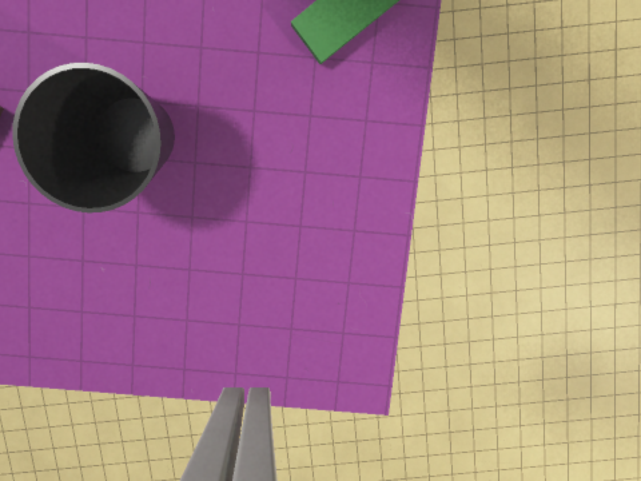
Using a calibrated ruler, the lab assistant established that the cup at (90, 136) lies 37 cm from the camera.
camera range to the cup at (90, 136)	37 cm.
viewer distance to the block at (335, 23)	36 cm.
